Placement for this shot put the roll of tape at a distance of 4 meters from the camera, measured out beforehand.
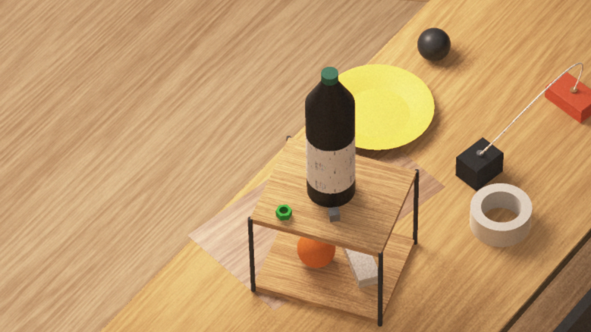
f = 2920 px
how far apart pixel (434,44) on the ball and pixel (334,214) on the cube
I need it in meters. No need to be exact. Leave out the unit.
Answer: 0.5
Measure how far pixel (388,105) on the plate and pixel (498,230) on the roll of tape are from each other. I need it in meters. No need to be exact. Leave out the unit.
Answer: 0.3
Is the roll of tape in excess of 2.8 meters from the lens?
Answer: Yes
